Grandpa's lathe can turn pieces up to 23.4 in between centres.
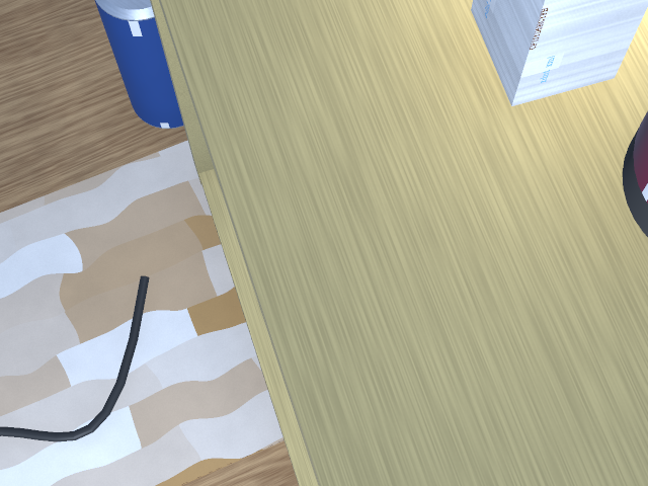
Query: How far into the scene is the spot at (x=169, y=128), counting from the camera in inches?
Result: Approx. 27.7 in
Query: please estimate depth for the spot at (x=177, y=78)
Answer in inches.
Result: Approx. 22.4 in
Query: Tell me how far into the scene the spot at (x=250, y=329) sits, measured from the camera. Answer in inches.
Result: Approx. 25 in
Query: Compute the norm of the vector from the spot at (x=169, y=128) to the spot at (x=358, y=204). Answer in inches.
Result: Approx. 14.3 in
